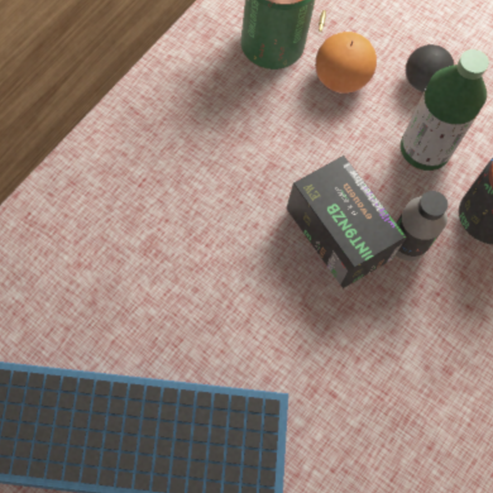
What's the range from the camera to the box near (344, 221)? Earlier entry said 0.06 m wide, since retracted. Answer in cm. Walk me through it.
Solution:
Physical size ≈ 9.5 cm
Opposite edges: (310, 243), (375, 197)
Size in pixels = √((375 - 310)² + (243 - 197)²) = 80 px
Focal length ≈ 810 px
Distance = focal length · physical size / size in pixels = 810 · 9.5 / 80 = 96.2 cm
